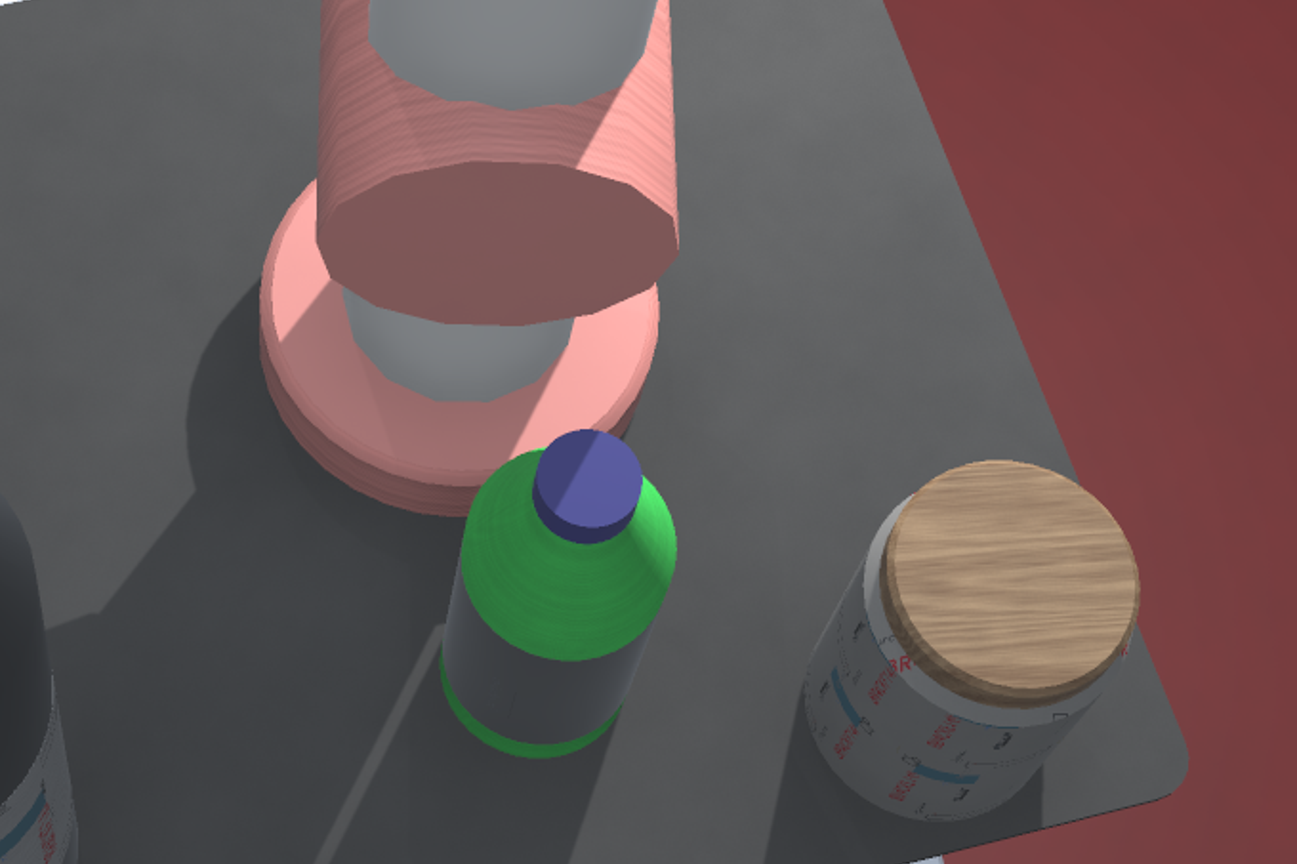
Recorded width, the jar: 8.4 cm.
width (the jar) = 8.4 cm
